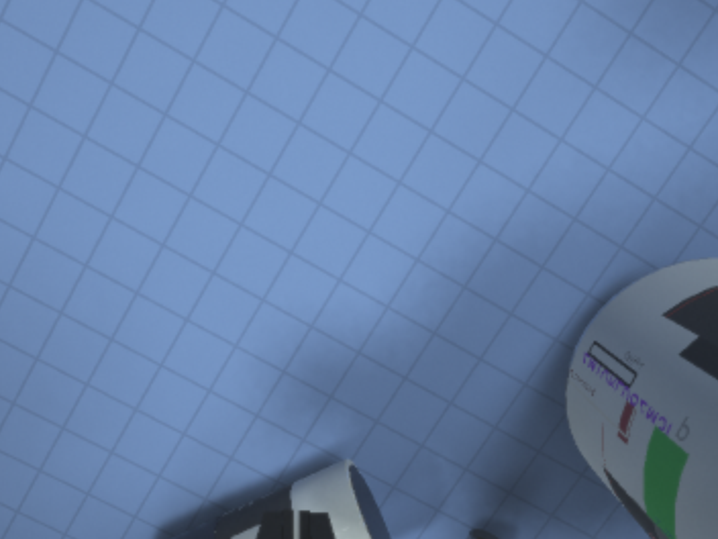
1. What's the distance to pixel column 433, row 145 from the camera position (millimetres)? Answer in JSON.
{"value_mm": 124}
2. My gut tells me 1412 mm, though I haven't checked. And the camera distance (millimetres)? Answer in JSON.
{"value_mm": 124}
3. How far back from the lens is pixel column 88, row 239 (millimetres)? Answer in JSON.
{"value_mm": 122}
